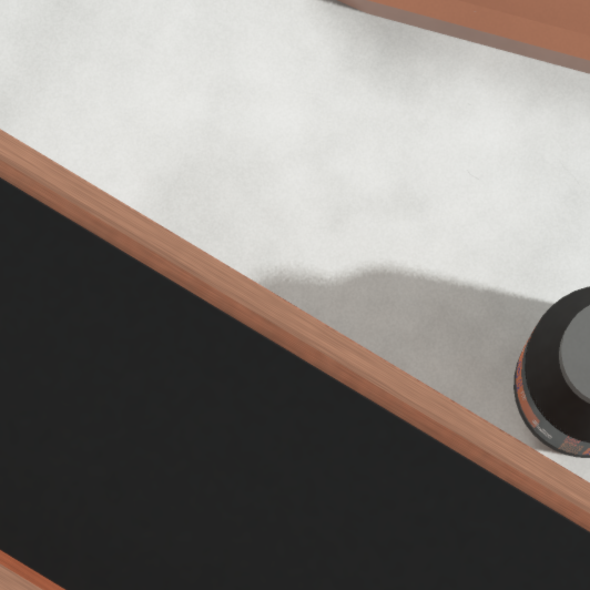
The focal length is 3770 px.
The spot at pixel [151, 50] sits 47 inches from the camera.
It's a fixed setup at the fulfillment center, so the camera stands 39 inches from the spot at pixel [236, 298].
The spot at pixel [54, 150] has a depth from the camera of 47.3 inches.
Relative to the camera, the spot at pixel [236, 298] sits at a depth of 39 inches.
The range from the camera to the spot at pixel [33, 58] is 47.4 inches.
